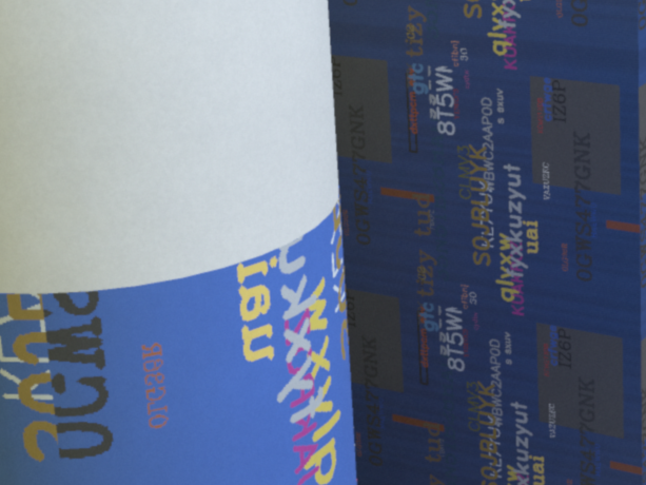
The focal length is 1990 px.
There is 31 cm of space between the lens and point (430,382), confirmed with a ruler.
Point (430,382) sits 31 cm from the camera.
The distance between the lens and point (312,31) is 22 cm.
